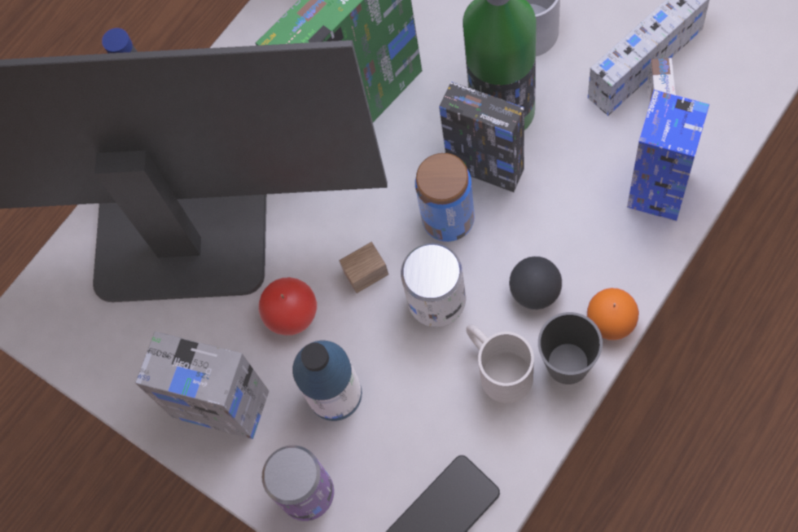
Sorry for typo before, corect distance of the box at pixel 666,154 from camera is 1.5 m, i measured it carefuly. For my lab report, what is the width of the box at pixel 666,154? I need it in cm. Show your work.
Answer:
Depth ≈ 150.0 cm (as stated)
Endpoints: (637, 147), (692, 162)
Span in the image = √((692 − 637)² + (162 − 147)²) = 57 px
Focal length ≈ 1310 px
Physical span = depth × span in the image ÷ focal length = 150.0 × 57 ÷ 1310 = 6.5 cm
